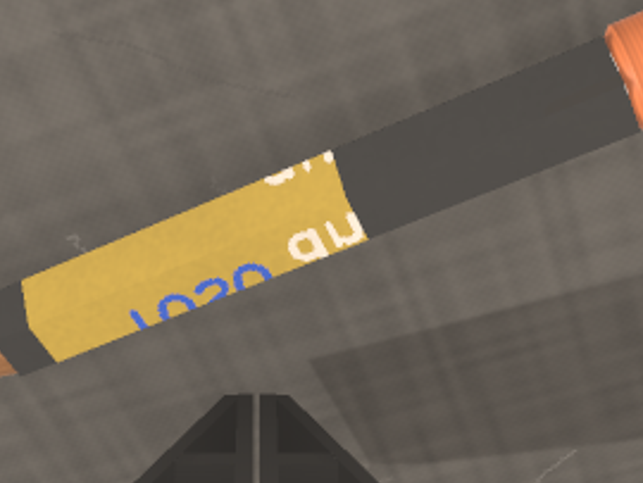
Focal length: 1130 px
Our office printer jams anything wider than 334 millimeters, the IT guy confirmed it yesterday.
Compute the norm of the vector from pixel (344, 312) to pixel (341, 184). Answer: approx. 23 millimeters
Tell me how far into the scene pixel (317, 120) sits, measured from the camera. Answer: approx. 104 millimeters
